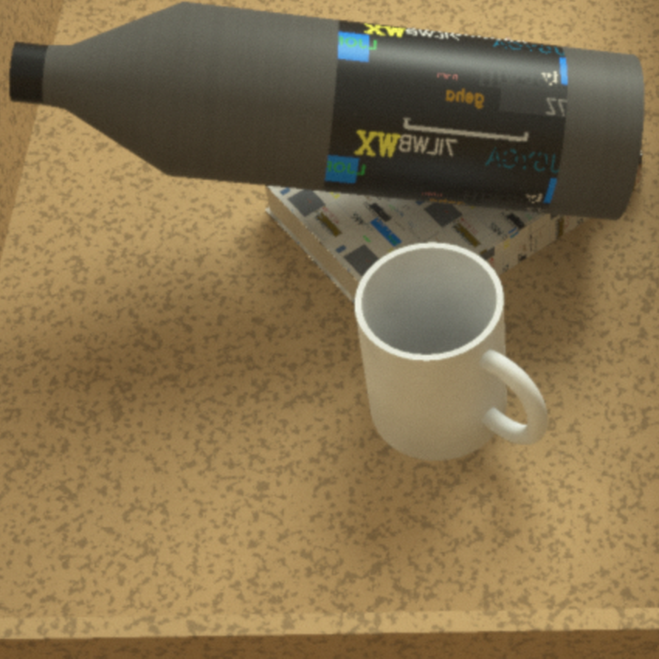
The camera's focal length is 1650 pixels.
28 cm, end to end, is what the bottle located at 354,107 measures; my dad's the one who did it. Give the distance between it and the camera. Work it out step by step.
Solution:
Real span = 28.0 cm (from the question)
Edge pixels: (9, 72), (642, 135)
Span in pixels = √((642 − 9)² + (135 − 72)²) = 636 px
Depth = focal length × real span / span in pixels = 1650 × 28.0 / 636 = 72.6 cm
